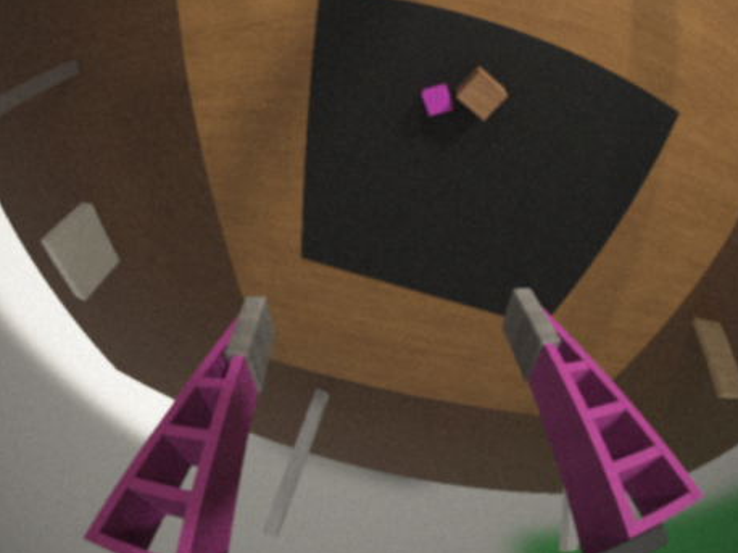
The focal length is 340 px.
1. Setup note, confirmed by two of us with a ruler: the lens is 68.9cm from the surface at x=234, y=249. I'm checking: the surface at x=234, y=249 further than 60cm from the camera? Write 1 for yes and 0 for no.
1
